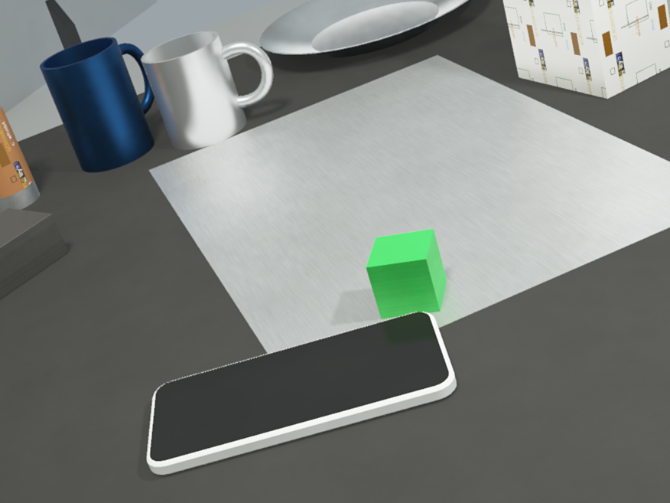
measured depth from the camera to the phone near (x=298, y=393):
55.5 centimeters
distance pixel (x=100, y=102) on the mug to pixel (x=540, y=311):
49.4 centimeters
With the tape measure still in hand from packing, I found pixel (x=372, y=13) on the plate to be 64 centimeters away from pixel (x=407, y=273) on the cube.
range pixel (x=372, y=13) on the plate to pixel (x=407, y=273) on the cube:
64 centimeters
